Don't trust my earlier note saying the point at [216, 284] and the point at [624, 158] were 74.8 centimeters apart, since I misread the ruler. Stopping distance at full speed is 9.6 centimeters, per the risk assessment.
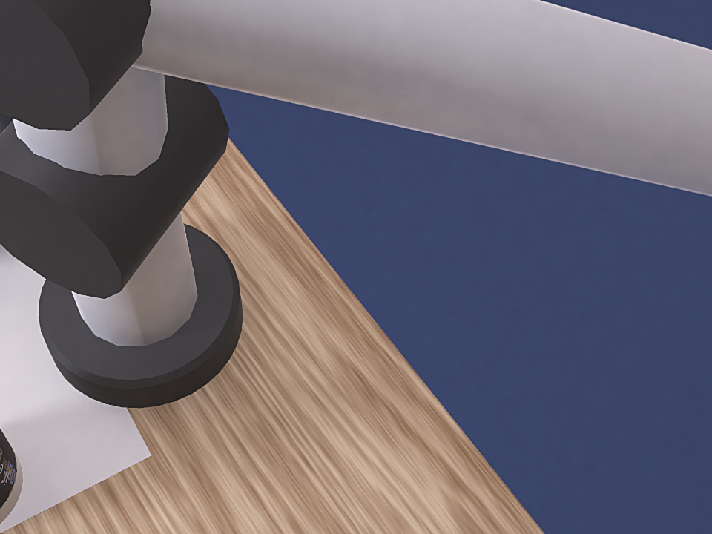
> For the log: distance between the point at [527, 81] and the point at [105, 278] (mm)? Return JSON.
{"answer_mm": 235}
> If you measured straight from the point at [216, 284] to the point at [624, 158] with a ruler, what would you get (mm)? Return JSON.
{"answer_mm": 278}
